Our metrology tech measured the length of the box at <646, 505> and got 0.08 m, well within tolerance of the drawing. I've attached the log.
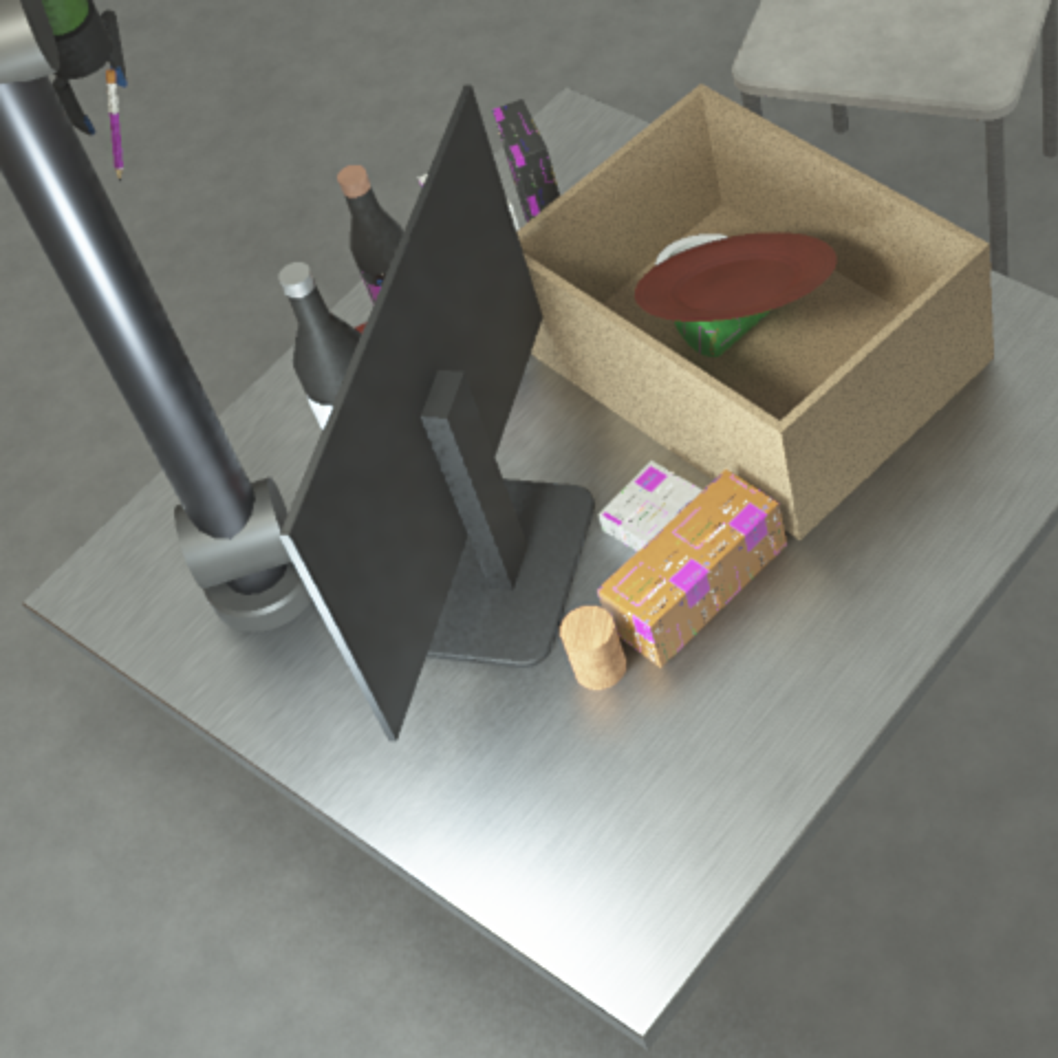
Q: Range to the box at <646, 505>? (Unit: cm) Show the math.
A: Actual size = 8.0 cm (given)
Opposite edges: (615, 537), (676, 476)
Apparent size = sqrt((676 - 615)^2 + (537 - 476)^2) = 86 px
Focal length: about 2010 px
Distance = focal length * actual size / apparent size = 2010 * 8.0 / 86 = 187.0 cm
